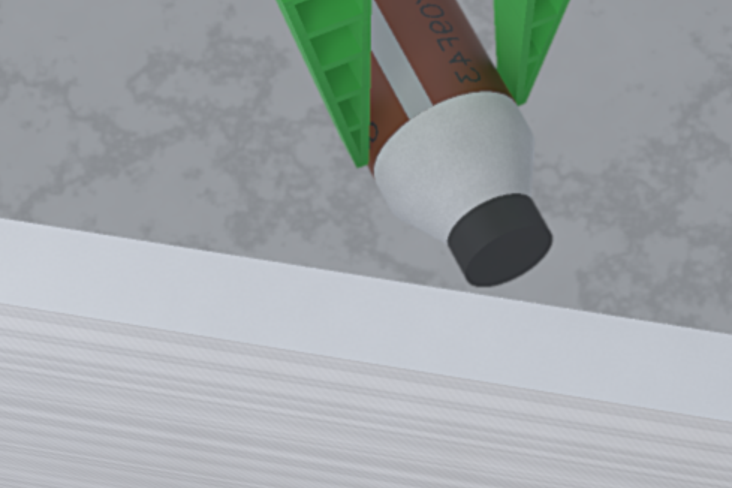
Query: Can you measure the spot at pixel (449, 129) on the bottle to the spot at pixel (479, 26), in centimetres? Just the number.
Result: 108.9
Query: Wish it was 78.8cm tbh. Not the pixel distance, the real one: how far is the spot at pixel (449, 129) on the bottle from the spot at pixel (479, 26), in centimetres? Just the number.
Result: 108.9
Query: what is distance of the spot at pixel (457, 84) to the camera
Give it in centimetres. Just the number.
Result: 87.6
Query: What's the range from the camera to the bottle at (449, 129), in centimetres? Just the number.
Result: 86.7
